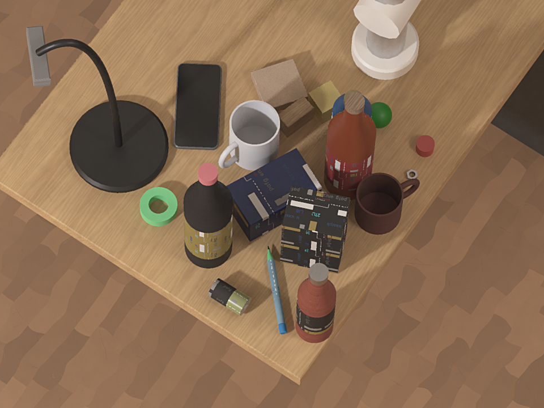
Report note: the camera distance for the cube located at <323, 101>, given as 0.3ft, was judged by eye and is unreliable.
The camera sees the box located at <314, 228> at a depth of 15.7ft.
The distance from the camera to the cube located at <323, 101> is 16.4ft.
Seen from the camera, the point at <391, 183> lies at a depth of 16.2ft.
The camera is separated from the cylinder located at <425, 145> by 16.4ft.
